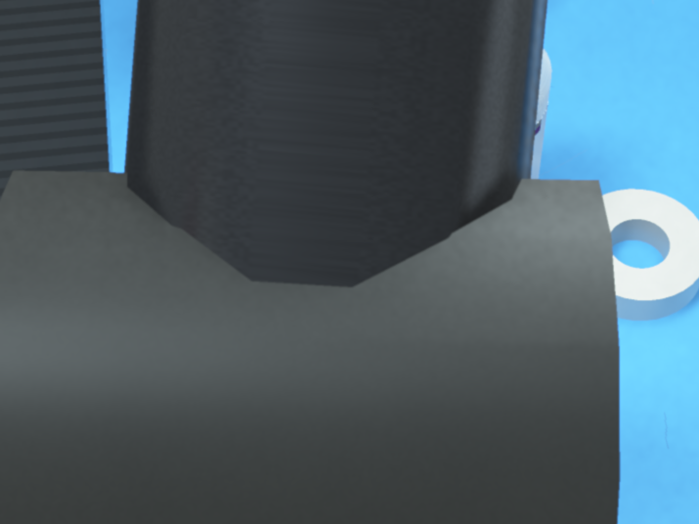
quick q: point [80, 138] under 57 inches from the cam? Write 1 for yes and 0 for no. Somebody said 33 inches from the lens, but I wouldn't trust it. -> 0
